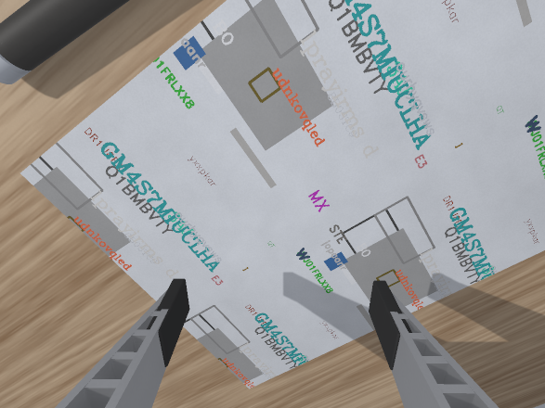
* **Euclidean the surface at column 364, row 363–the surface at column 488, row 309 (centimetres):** 9.3
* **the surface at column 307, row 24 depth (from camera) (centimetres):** 13.9
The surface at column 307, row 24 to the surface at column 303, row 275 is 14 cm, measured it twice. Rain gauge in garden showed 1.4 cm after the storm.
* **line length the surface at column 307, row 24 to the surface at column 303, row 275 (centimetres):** 14
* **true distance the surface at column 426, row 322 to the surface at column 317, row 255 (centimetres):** 9.7
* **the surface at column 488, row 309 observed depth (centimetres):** 20.7
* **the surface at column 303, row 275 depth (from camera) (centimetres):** 19.6
